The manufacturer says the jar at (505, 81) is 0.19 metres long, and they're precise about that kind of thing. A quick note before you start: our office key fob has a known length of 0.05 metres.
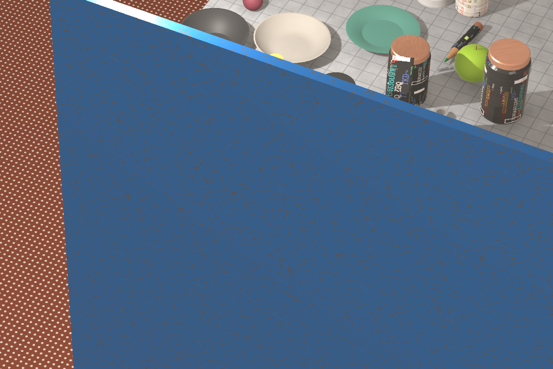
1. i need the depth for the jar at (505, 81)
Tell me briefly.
The distance between the lens and the jar at (505, 81) is 4.38 metres.
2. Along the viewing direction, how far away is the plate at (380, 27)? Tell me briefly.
The distance from the camera to the plate at (380, 27) is 4.71 metres.
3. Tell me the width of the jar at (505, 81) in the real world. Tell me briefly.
The physical width of the jar at (505, 81) comes out to 0.1 metres.
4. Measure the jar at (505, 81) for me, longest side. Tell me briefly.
The longest visible dimension of the jar at (505, 81) is 0.19 metres.
